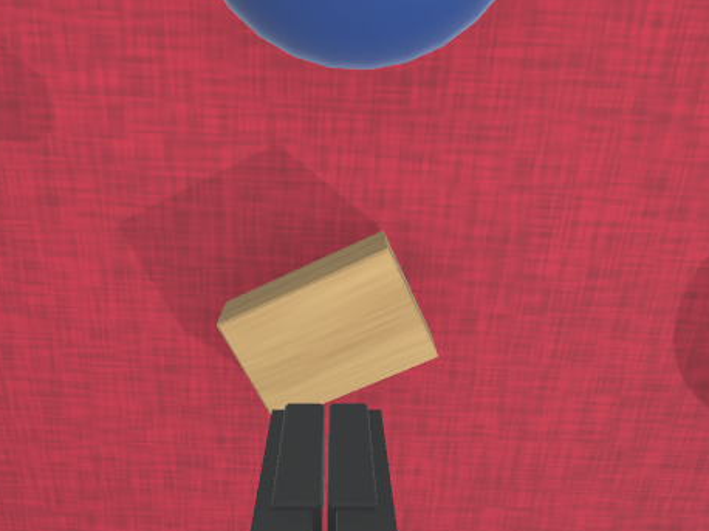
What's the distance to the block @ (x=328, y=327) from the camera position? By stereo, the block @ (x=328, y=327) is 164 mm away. 164 mm.
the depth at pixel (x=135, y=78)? ~159 mm.
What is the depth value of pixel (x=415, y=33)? ~111 mm.
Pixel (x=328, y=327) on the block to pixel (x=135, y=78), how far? ~79 mm.
